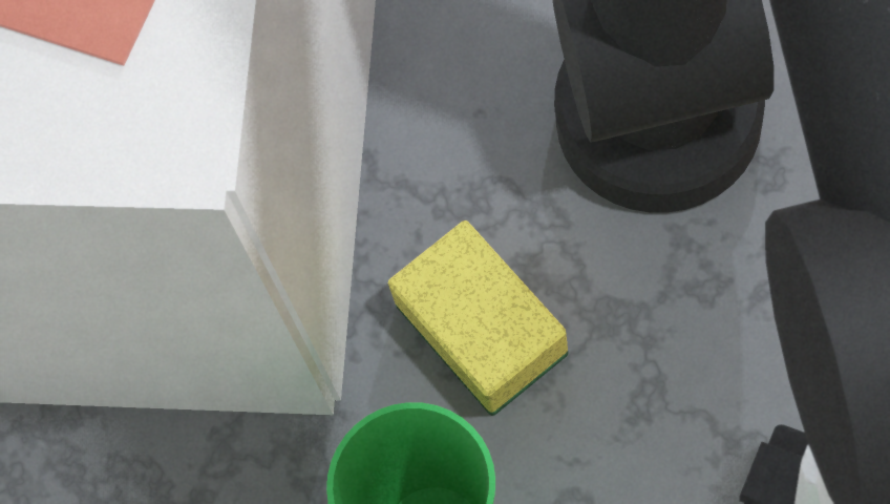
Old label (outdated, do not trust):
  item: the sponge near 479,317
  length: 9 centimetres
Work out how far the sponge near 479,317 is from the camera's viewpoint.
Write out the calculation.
Real size ≈ 9.2 cm
Edge pixels: (423, 252), (535, 381)
Size in the image = √((535 − 423)² + (381 − 252)²) = 171 px
Focal length ≈ 1970 px
Distance = focal length × real size / size in the image = 1970 × 9.2 / 171 = 106.0 cm
